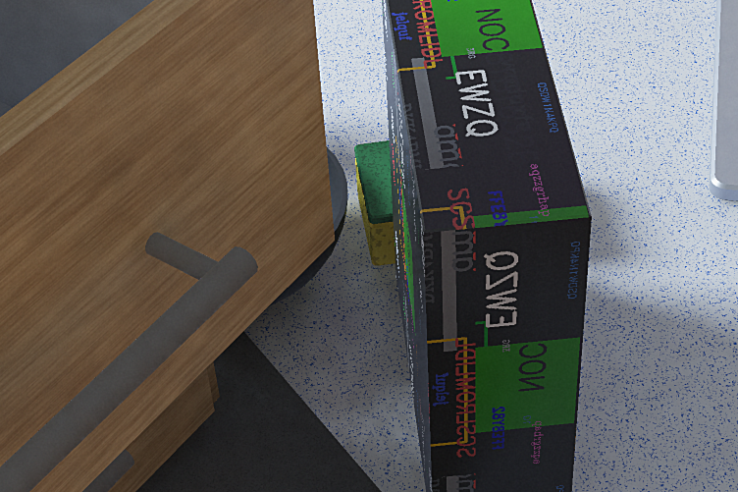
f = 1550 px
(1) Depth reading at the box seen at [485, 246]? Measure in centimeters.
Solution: 57.7
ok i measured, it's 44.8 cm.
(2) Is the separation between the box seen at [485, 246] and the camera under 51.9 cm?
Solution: Yes.
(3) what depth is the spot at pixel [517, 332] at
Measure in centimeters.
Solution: 47.5
